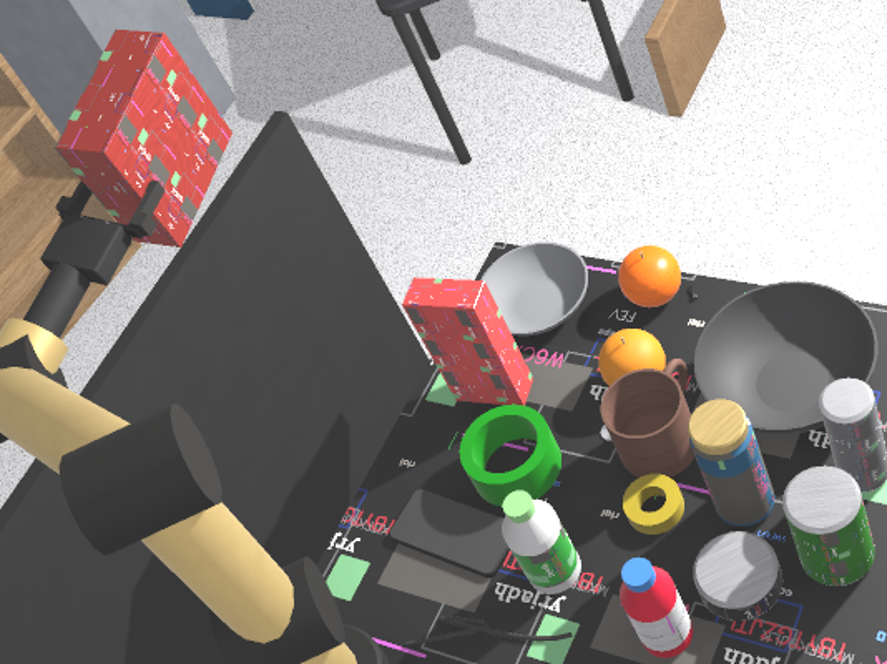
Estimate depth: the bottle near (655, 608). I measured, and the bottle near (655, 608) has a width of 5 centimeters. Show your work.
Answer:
True span ≈ 5.0 cm, as given
Edges: (630, 619), (679, 594)
Apparent span = √((679 - 630)² + (619 - 594)²) = 55 px
Focal length ≈ 1530 px
Depth = focal length · true span / apparent span = 1530 · 5.0 / 55 = 139.1 cm
